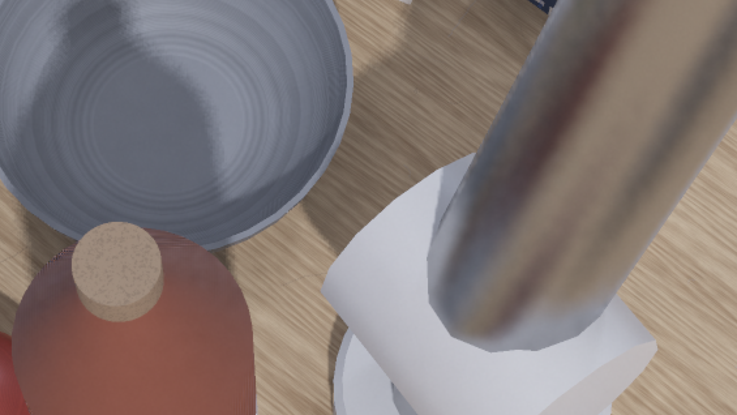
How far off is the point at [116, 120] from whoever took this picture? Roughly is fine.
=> The camera sees the point at [116, 120] at a depth of 113 cm.
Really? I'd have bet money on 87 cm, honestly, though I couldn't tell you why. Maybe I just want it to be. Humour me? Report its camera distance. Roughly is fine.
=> The distance between the lens and the point at [116, 120] is 113 cm.
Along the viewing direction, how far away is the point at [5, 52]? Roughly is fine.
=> The depth of the point at [5, 52] is 110 cm.
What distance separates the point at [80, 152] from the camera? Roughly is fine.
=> In camera coordinates, the point at [80, 152] has a depth of 112 cm.
